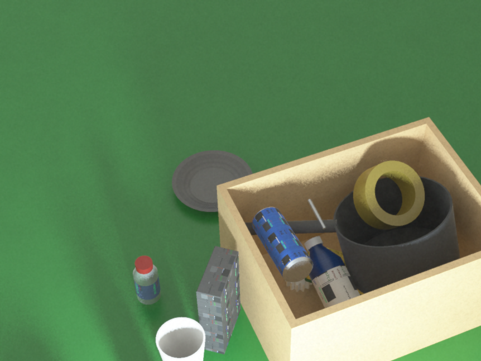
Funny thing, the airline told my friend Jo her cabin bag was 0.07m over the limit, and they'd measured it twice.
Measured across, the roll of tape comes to 0.12m.
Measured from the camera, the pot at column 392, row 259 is 1.52m away.
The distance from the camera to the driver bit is 1.61m.
